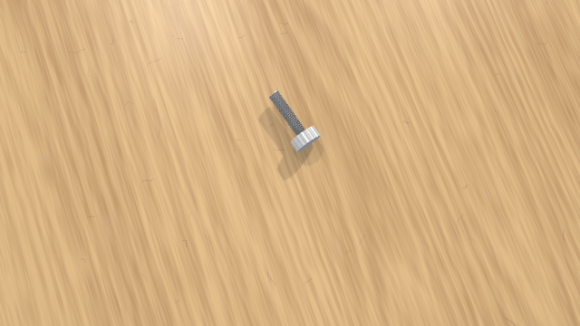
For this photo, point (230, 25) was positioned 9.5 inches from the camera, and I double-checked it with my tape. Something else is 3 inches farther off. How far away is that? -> 12.5 inches
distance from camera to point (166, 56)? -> 9.3 inches
